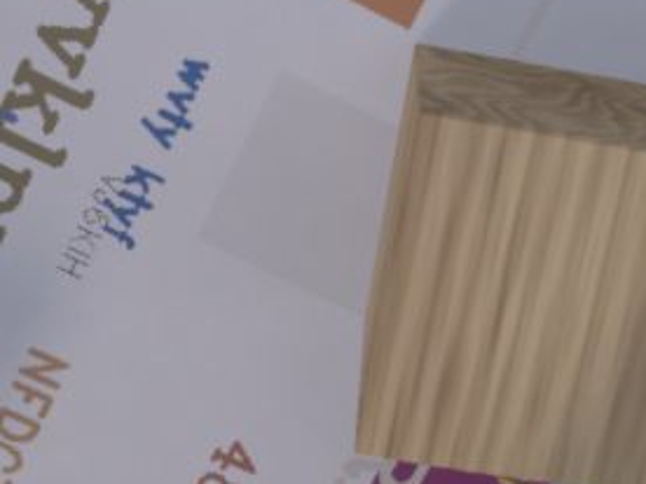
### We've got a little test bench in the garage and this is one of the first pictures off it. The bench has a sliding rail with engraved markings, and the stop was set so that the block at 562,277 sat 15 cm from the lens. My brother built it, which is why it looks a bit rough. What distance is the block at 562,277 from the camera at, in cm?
15 cm

